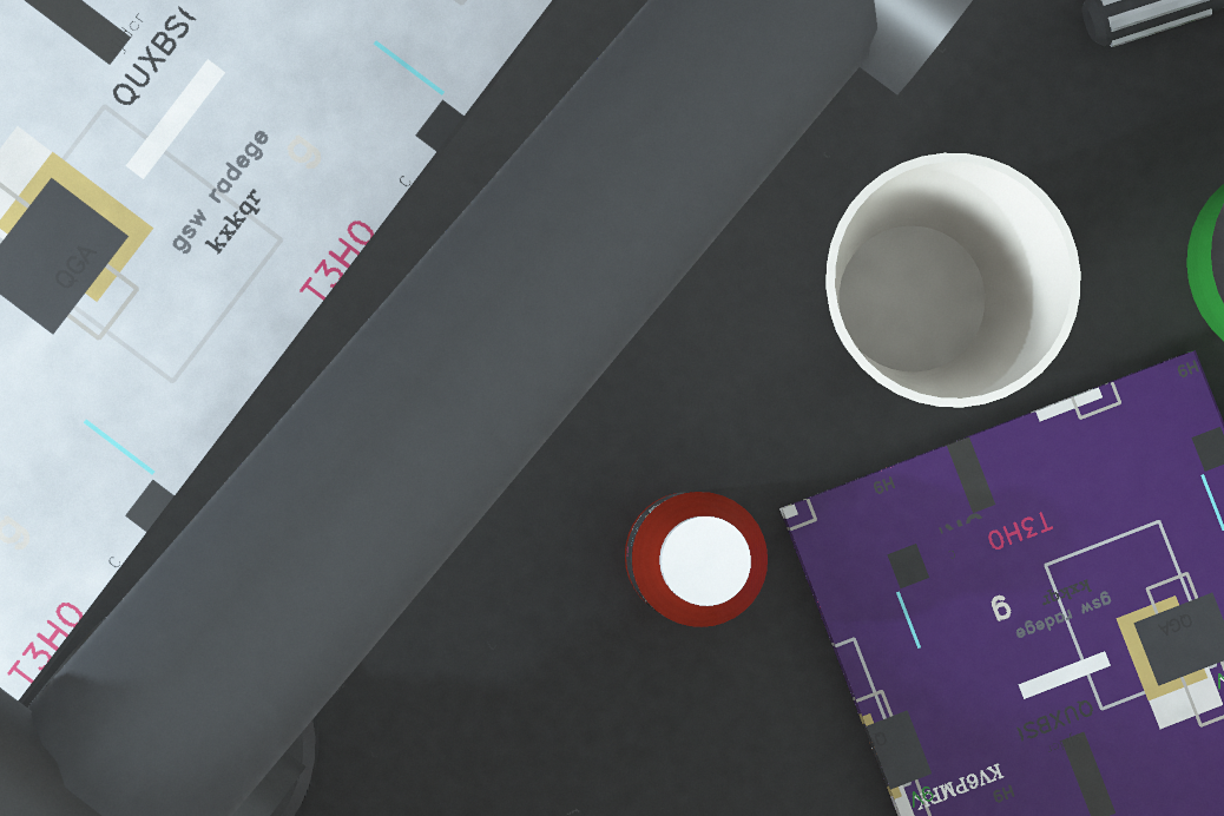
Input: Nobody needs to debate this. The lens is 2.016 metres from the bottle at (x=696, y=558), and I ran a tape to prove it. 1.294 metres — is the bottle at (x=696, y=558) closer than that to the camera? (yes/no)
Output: no
